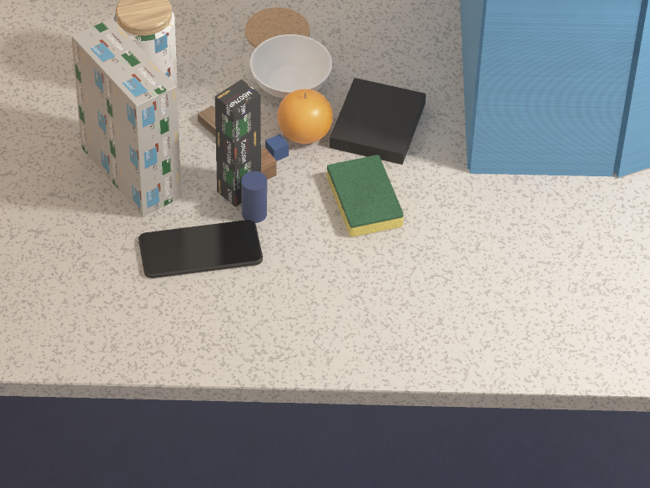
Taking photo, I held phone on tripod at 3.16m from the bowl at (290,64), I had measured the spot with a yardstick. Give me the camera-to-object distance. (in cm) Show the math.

Distance from the camera = 316.0 cm (as stated)
No estimate is needed, so the answer is 316.0 cm.
